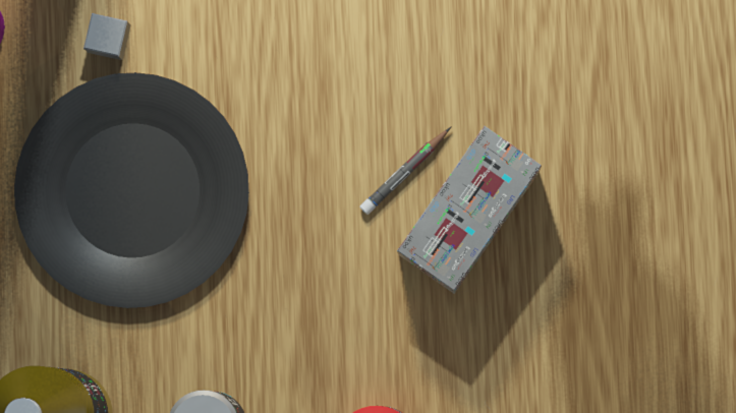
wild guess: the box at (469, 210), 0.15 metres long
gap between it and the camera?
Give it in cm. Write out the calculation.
True size ≈ 14.3 cm
Edges: (424, 273), (513, 146)
Apparent size = sqrt((513 - 424)^2 + (273 - 146)^2) = 155 px
Focal length ≈ 3160 px
Depth = focal length * true size / apparent size = 3160 * 14.3 / 155 = 291.5 cm
